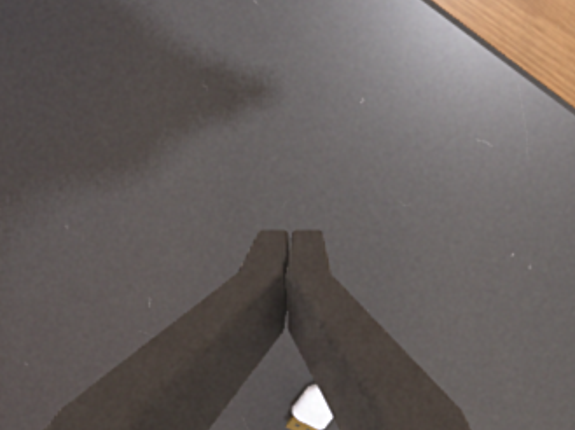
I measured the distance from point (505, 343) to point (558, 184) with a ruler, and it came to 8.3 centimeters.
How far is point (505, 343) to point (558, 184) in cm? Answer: 8.3 centimeters
